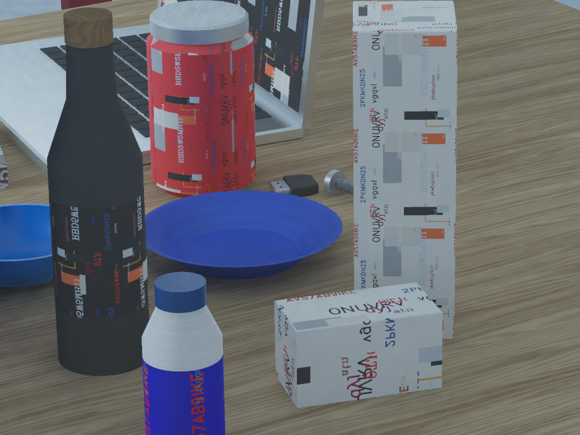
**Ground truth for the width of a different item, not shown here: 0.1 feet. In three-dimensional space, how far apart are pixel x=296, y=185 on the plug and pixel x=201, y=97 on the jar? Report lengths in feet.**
around 0.3 feet

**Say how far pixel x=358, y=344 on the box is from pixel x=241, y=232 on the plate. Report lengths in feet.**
around 0.9 feet

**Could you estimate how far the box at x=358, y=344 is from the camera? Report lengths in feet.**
around 4.7 feet

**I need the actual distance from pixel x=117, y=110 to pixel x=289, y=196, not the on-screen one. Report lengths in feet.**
around 1 foot

